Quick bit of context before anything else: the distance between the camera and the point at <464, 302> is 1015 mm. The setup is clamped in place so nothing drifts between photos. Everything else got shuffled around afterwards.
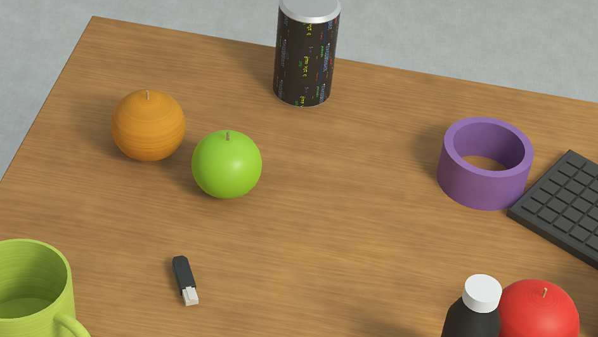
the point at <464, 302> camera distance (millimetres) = 1015
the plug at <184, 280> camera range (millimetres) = 1178
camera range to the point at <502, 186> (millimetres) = 1289
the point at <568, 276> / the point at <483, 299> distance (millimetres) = 282
